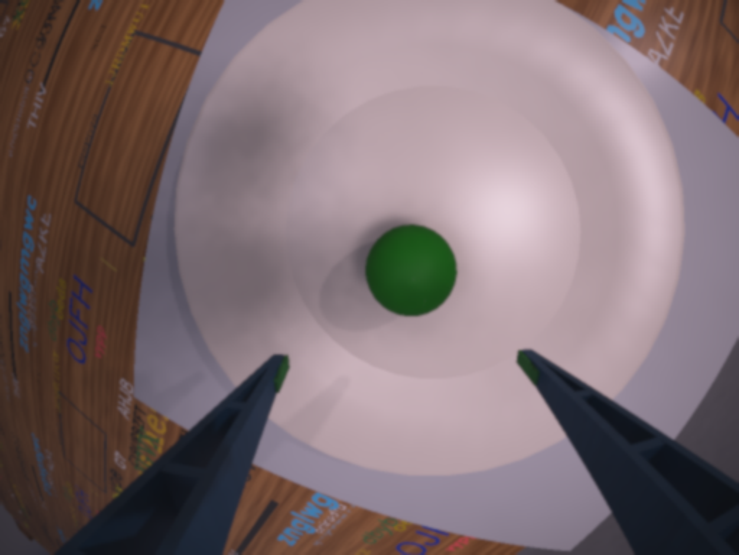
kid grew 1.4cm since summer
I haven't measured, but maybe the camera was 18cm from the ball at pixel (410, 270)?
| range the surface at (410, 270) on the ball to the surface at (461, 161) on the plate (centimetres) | 6.3 |
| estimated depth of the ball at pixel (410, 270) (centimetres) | 13.7 |
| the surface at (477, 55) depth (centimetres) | 14.1 |
